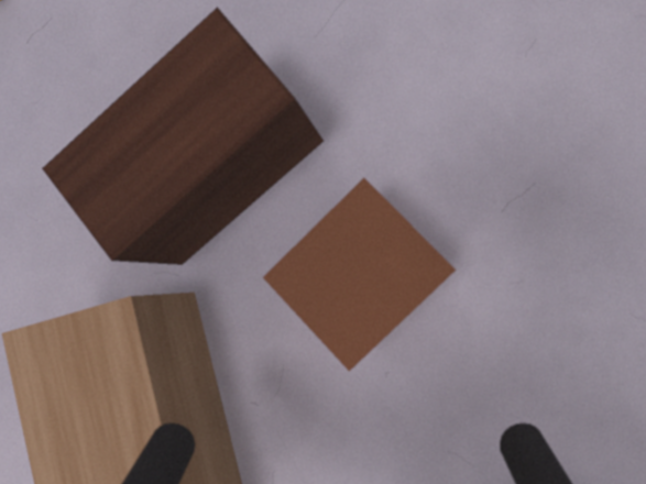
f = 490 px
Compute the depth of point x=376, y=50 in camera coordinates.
189 mm
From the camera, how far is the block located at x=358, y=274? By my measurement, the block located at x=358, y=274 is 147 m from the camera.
About 147 mm, going by the photo. Is 147 m a typo?
